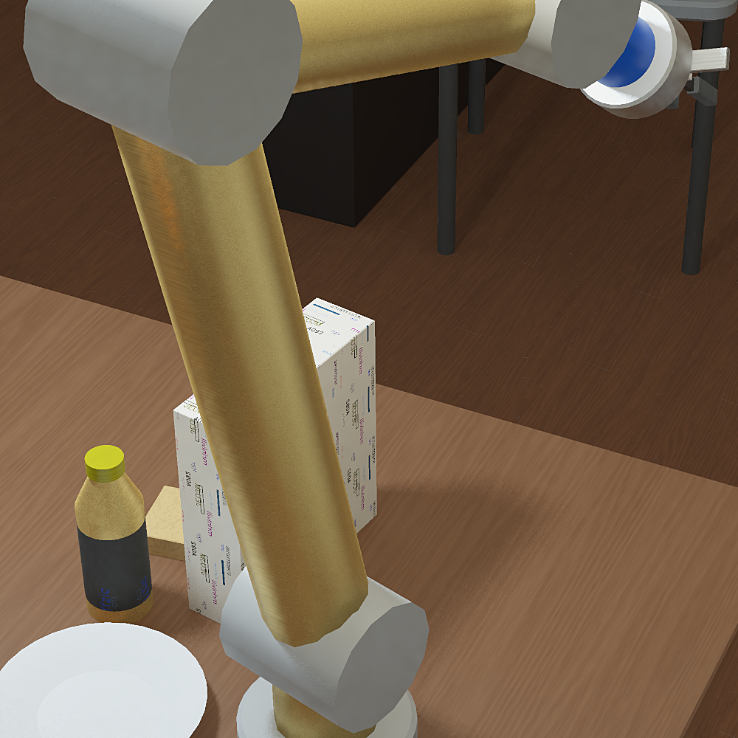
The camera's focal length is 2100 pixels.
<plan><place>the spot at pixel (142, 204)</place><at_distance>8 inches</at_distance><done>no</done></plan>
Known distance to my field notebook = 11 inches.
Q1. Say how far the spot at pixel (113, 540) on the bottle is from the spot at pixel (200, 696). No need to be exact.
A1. Roughly 6 inches.

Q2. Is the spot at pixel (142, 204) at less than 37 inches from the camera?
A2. no

